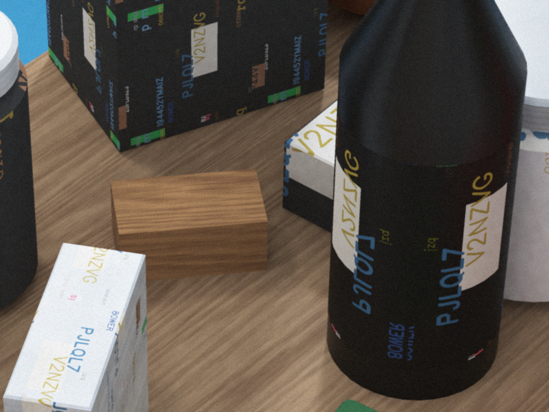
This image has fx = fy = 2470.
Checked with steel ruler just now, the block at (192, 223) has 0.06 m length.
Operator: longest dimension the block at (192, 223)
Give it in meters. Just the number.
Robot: 0.06
